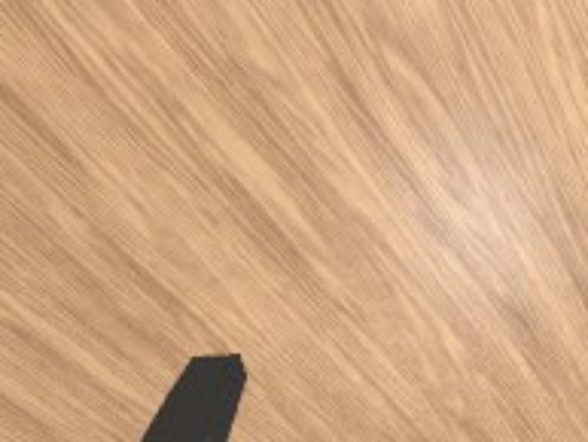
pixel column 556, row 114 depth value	0.311m
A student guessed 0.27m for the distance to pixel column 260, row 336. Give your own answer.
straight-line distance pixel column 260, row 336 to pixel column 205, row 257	0.055m
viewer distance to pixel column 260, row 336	0.385m
